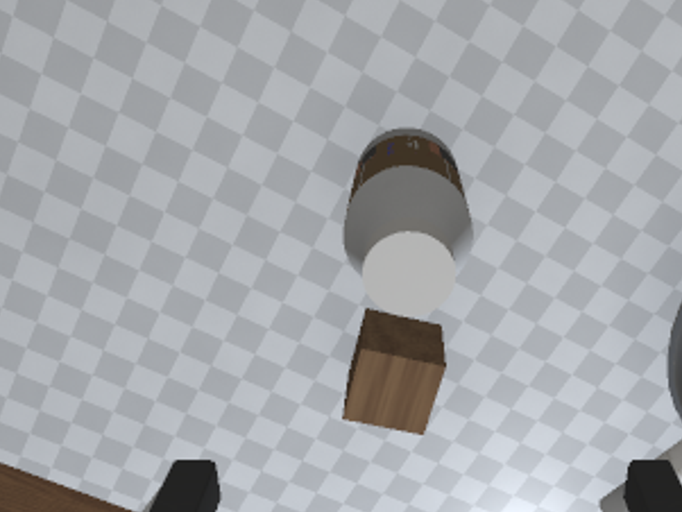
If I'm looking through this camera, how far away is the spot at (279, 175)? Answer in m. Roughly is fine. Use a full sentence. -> The depth of the spot at (279, 175) is 0.32 m.
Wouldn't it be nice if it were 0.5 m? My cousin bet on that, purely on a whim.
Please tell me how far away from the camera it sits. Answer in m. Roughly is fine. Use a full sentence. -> In camera coordinates, the spot at (279, 175) has a depth of 0.32 m.
